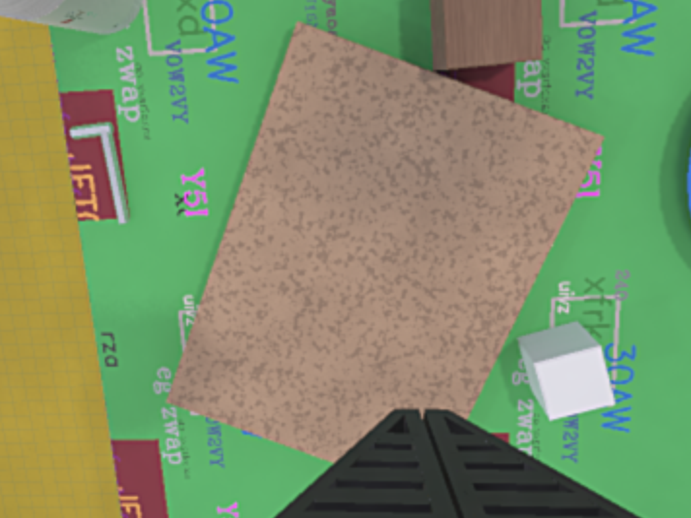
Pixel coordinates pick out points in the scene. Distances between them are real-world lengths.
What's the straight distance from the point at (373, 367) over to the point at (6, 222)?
113.3 cm

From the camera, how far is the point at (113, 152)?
36.5 cm

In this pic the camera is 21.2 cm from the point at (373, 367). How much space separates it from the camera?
21.2 cm

